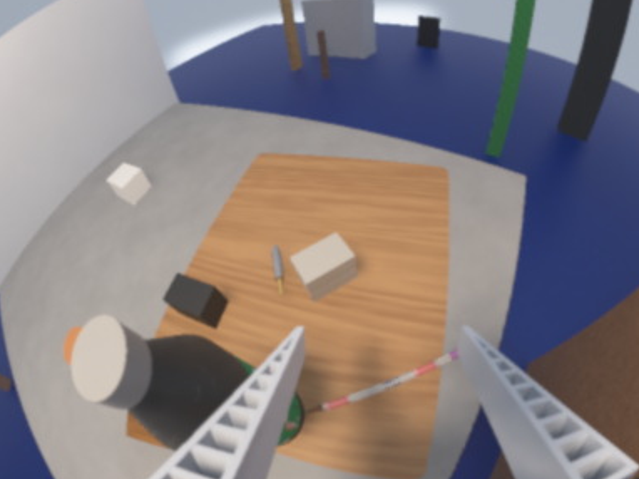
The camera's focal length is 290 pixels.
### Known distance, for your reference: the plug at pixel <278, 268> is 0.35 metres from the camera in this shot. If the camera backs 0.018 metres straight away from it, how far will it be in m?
0.368 metres

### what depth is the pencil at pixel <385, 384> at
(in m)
0.252 metres

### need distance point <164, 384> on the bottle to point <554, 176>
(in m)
2.202 metres

